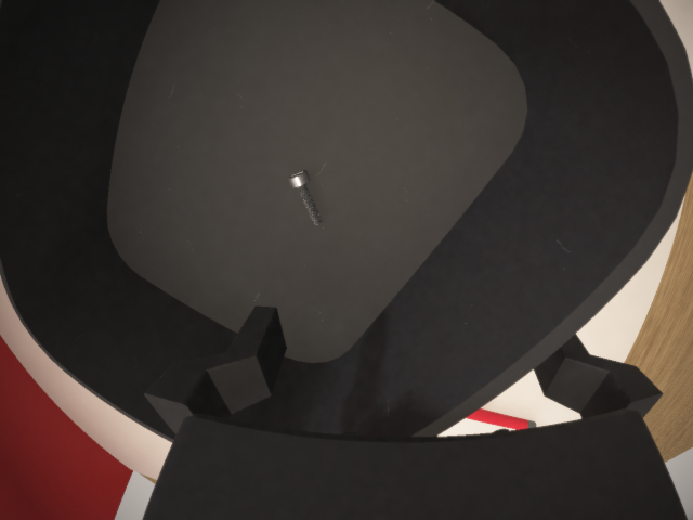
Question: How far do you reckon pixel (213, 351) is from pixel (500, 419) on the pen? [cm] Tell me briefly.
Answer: My estimate is 19.3 centimeters.

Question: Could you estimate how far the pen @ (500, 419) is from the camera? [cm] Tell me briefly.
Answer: Somewhere near 18.5 centimeters.

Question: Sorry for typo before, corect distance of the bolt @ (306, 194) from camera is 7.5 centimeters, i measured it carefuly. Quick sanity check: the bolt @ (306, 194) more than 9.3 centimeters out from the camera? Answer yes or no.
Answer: no

